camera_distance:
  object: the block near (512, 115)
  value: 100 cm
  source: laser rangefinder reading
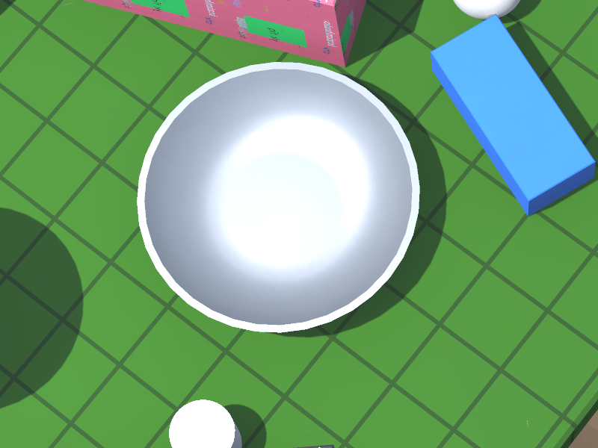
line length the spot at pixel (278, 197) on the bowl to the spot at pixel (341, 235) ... 3 cm
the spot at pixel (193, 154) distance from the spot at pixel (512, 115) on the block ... 15 cm
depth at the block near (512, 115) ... 100 cm
